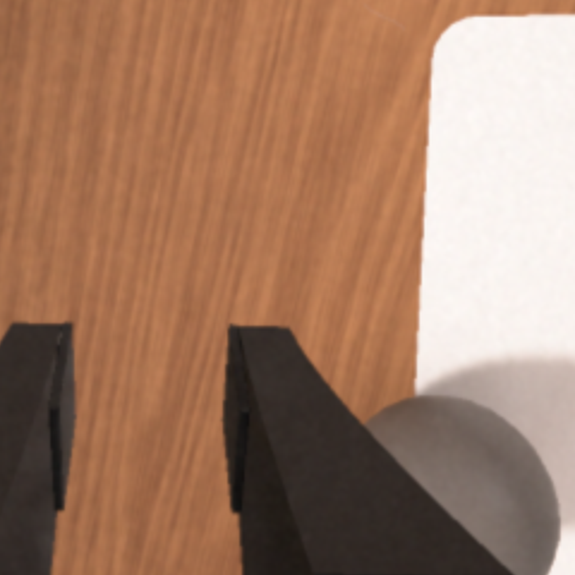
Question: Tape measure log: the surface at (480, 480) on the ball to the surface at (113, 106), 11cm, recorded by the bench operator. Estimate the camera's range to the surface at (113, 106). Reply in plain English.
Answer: The scene depth at the surface at (113, 106) is 18.2cm.

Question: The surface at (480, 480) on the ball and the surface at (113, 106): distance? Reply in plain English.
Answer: Measured in 3D, the distance from the surface at (480, 480) on the ball to the surface at (113, 106) is 11cm.

